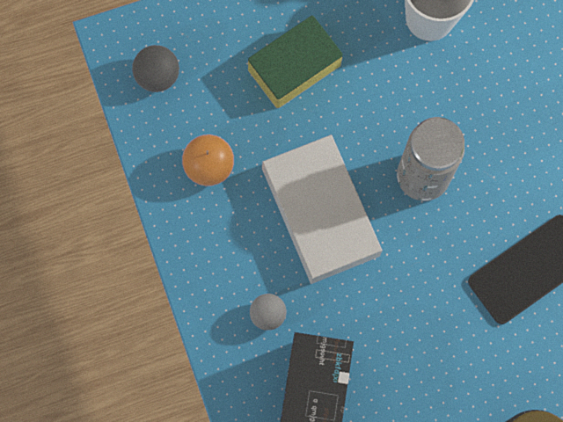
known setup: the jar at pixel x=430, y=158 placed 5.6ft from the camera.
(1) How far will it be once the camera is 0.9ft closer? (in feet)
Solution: That would be 4.7ft.
